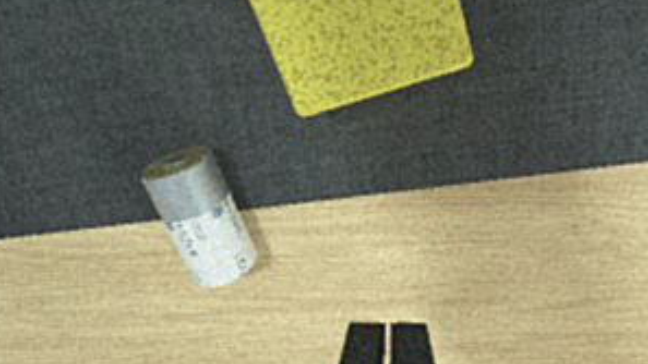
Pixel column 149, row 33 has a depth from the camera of 10 inches.
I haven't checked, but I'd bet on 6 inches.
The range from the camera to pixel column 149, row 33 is 10 inches.
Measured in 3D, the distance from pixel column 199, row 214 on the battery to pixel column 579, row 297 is 8 inches.
